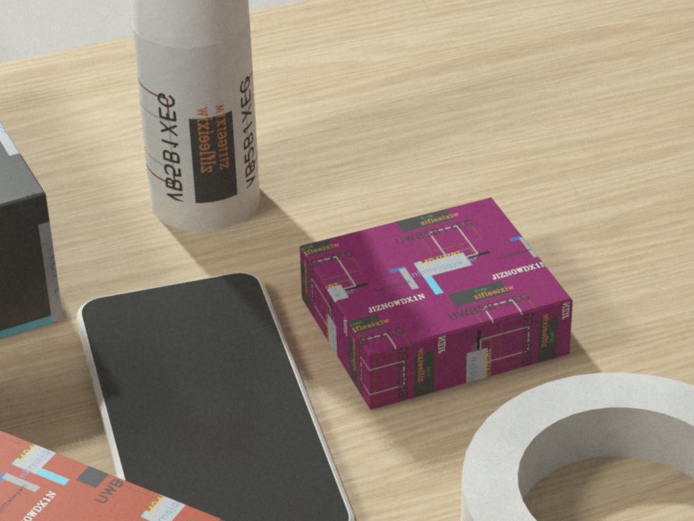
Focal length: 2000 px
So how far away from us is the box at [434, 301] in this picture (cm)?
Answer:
Looks like 76 centimetres.
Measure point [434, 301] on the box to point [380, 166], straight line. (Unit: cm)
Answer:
Around 14 centimetres, point to point.
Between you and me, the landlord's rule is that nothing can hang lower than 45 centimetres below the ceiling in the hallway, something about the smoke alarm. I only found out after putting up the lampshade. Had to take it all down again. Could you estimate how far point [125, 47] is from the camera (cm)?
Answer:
It's roughly 97 centimetres from the lens.
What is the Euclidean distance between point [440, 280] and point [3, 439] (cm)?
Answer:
Just about 20 centimetres.
